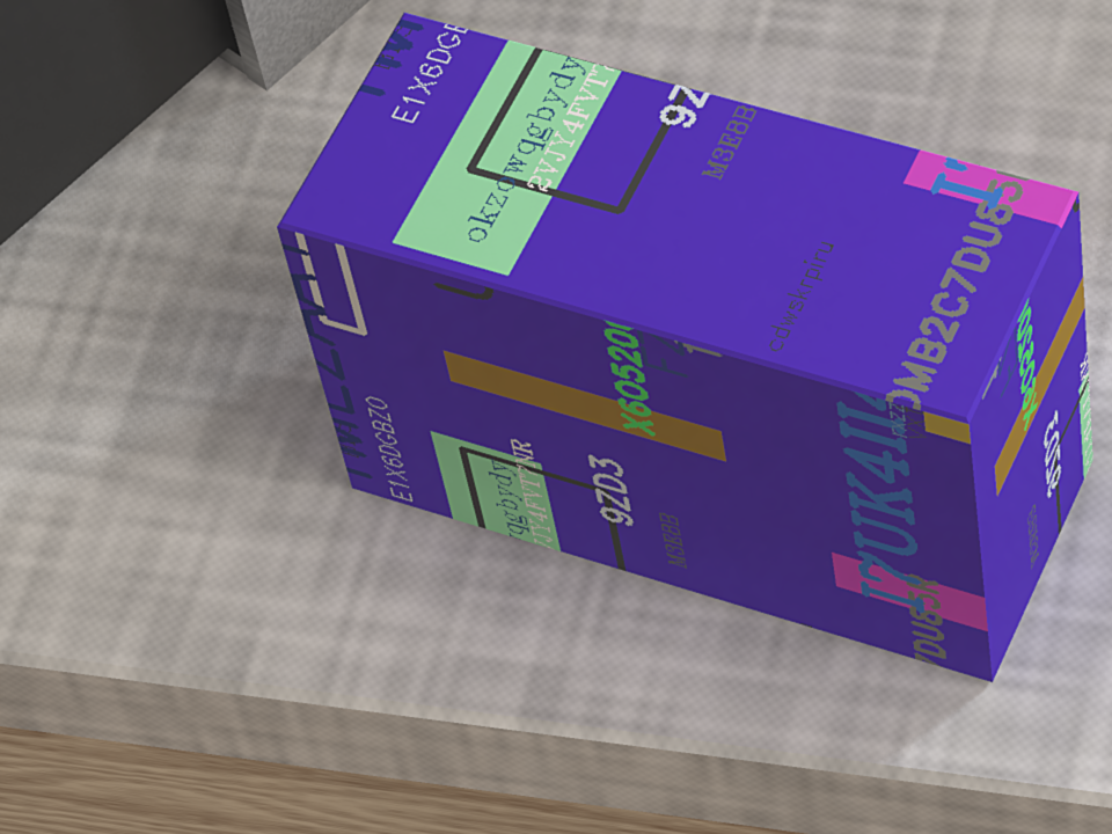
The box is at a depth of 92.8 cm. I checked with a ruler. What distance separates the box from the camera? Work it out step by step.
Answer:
Distance from the camera ≈ 92.8 cm, as given
Answer: 92.8 cm
